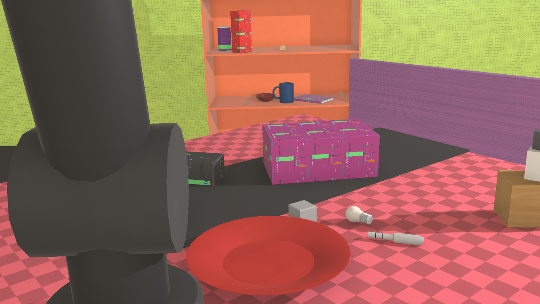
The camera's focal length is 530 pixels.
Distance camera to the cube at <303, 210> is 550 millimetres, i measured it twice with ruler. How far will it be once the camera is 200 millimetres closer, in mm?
350 millimetres.
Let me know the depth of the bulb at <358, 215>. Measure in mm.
556 millimetres.
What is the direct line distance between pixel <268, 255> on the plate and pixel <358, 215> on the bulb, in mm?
117 millimetres.
